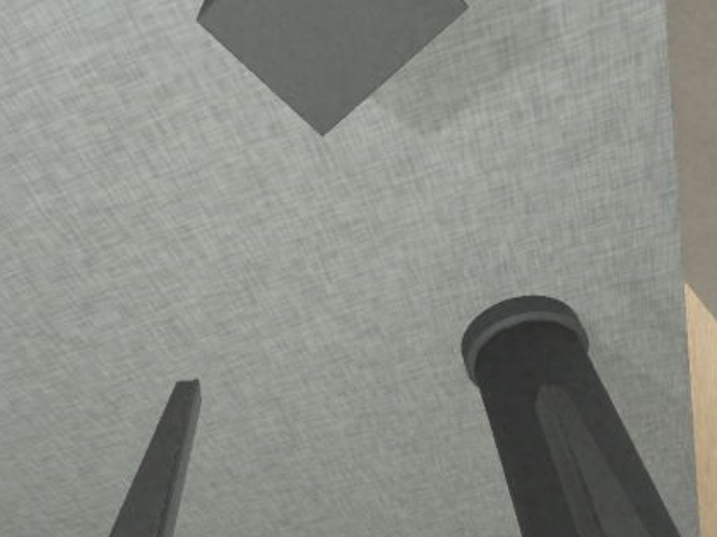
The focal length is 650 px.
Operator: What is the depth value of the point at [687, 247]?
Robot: Measured from the camera, the point at [687, 247] is 146.7 centimetres away.
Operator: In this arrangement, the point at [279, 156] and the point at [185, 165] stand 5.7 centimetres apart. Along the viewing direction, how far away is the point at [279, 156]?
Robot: Along the camera's viewing axis, the point at [279, 156] is 38.3 centimetres out.
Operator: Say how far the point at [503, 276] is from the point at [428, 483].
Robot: From the point at [503, 276] to the point at [428, 483] it is 24.3 centimetres.
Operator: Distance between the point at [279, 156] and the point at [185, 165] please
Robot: From the point at [279, 156] to the point at [185, 165] it is 5.7 centimetres.
